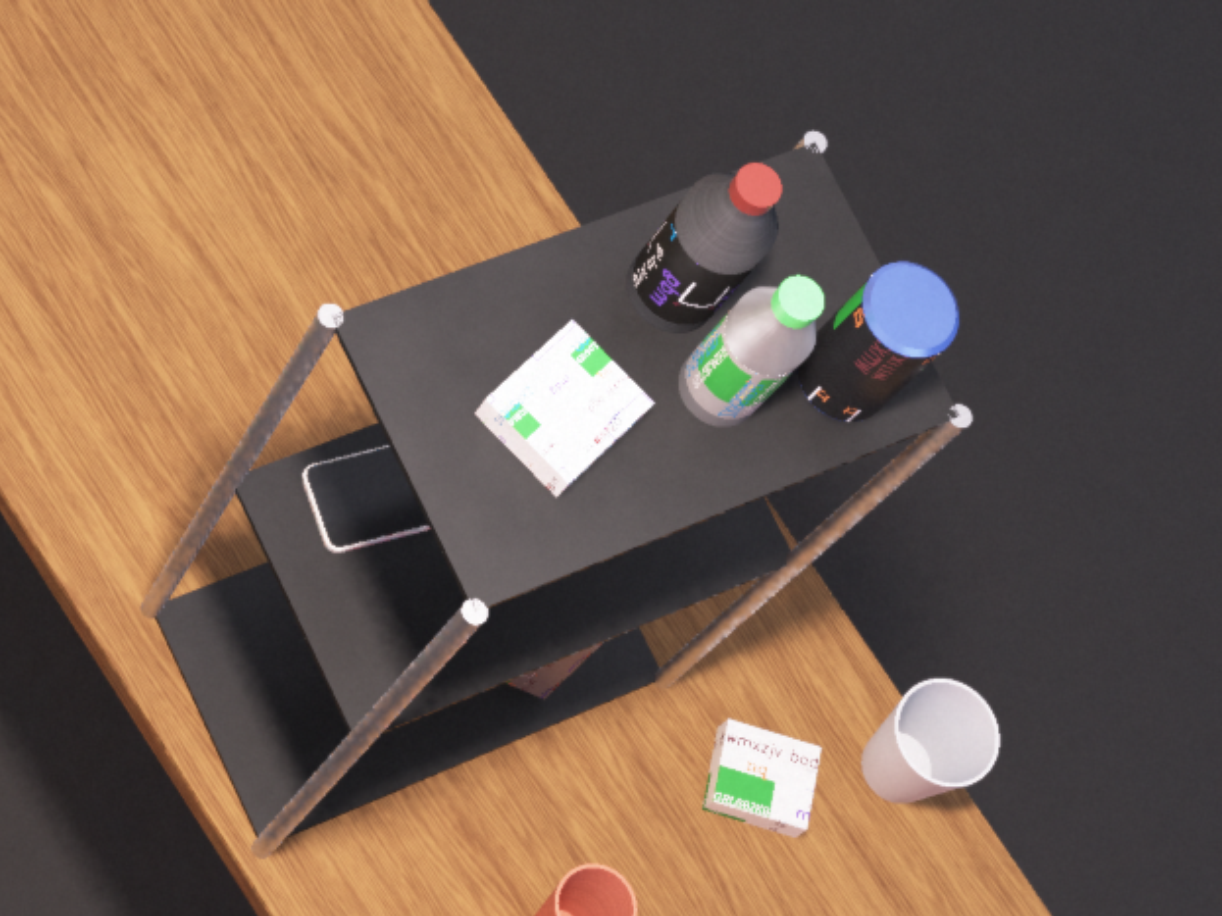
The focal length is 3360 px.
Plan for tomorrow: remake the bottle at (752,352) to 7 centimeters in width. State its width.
approximately 5 centimeters

